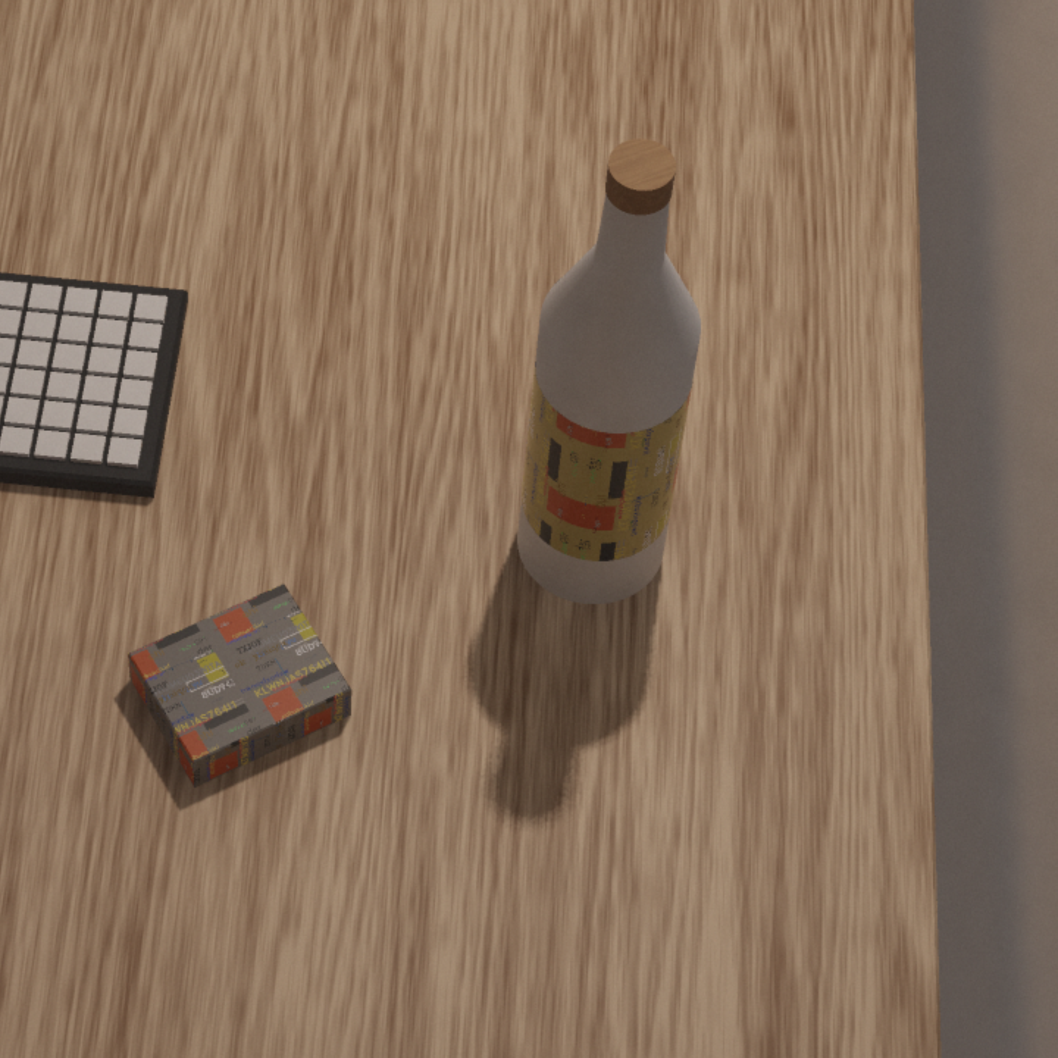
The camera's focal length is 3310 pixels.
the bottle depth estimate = 1.54 metres
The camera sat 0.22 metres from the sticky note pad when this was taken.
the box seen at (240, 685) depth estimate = 1.63 metres
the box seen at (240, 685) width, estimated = 0.09 metres
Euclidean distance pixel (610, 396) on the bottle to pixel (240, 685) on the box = 0.24 metres
